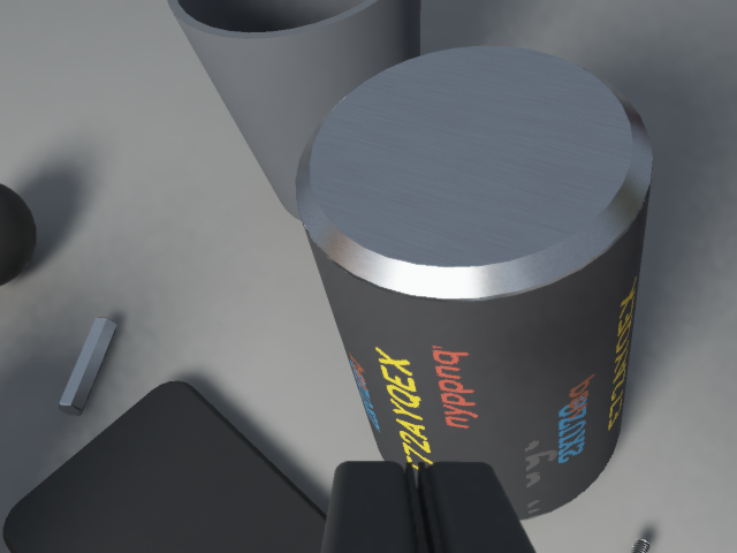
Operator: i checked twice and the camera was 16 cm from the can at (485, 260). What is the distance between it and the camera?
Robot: 16 cm.
